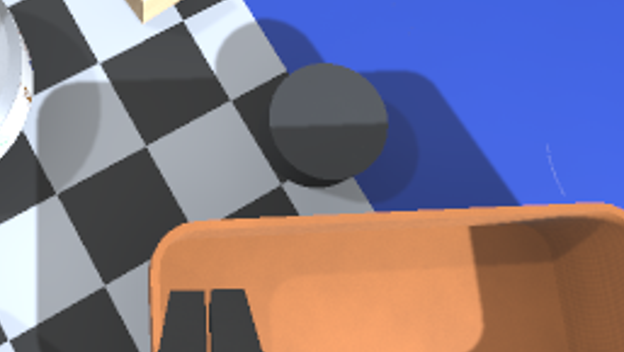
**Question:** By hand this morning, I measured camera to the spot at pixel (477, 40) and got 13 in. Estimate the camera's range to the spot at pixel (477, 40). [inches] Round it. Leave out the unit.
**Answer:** 13

